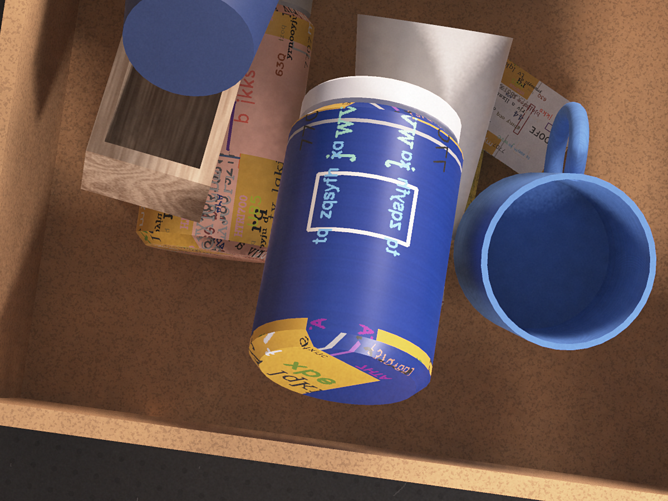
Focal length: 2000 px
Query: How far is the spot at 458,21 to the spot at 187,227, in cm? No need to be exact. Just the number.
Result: 21
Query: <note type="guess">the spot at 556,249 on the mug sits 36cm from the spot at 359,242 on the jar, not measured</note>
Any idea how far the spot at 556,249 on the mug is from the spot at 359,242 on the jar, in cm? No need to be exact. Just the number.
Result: 17
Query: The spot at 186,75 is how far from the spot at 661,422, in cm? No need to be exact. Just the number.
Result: 37
